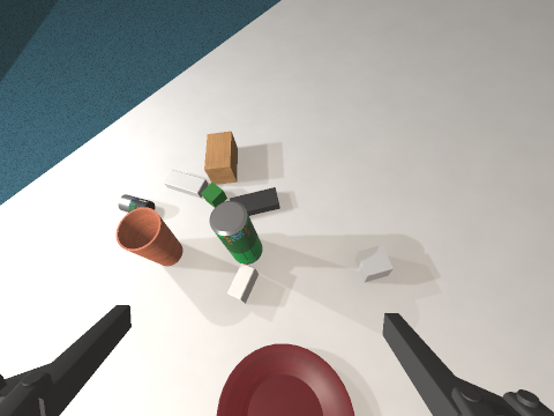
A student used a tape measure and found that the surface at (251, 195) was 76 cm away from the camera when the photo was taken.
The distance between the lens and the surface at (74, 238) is 79.5 cm.
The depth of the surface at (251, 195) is 76 cm.
